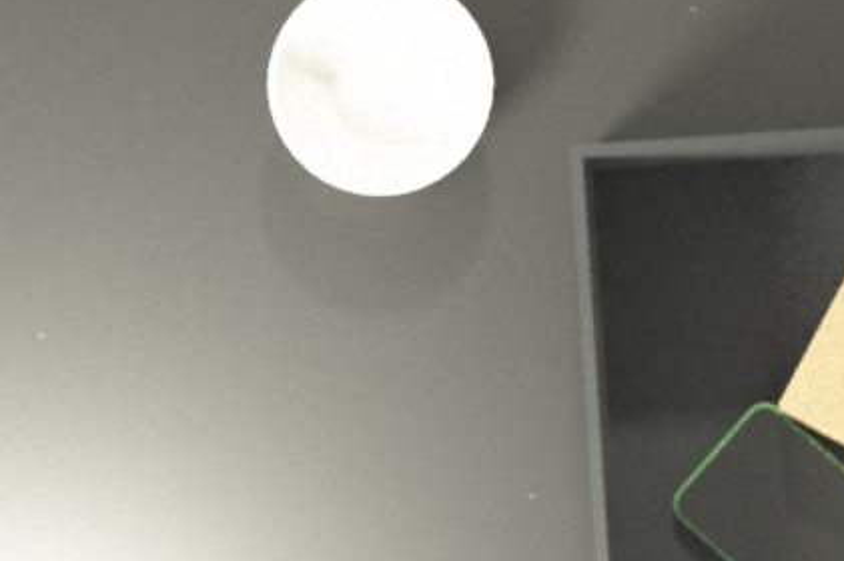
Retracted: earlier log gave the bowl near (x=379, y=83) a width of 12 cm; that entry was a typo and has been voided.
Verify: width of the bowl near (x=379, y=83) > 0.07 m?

yes

